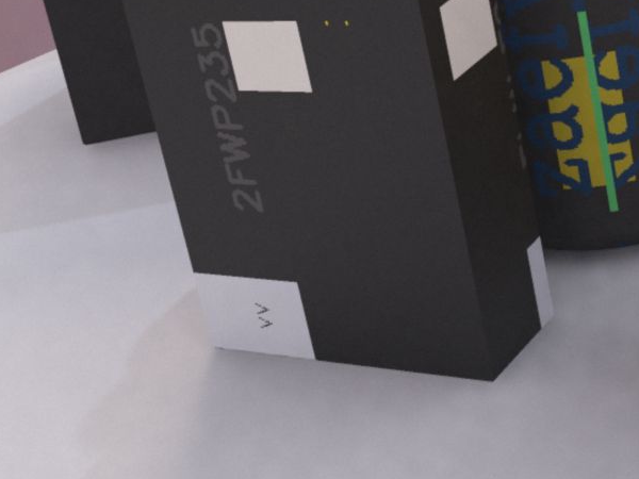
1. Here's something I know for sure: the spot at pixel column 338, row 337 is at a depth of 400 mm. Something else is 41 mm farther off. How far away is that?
441 mm
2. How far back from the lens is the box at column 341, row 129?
roughly 374 mm
